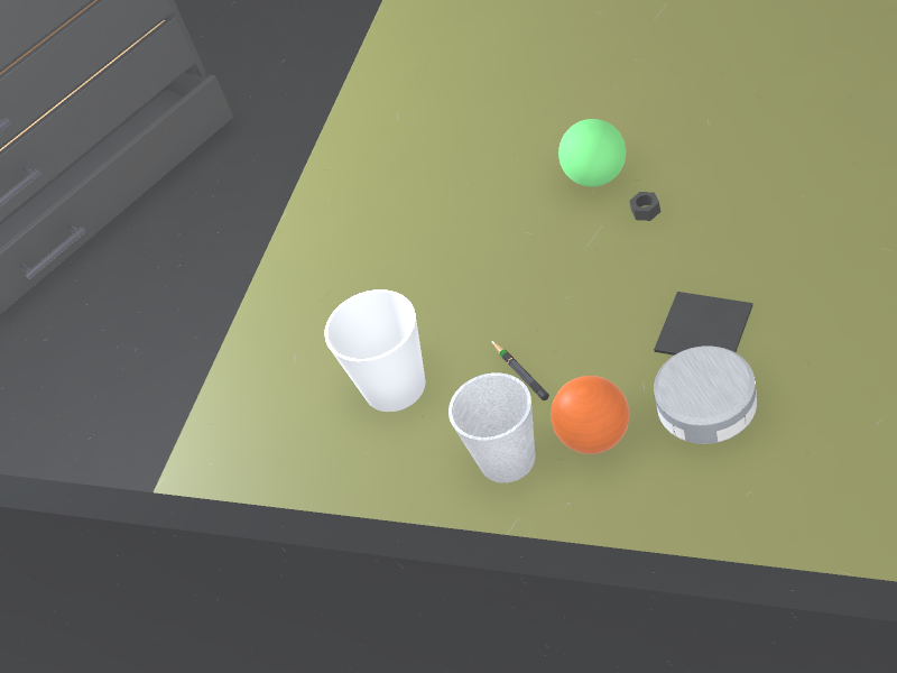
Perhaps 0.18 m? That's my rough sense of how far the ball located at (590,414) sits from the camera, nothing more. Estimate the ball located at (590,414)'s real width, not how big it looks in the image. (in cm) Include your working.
Distance: about 124.0 cm
Edges: (551, 415), (629, 415)
Size in pixels = 629 - 551 = 78 px
Focal length: about 1480 px
True size = distance * size in pixels / focal length = 124.0 * 78 / 1480 = 6.5 cm
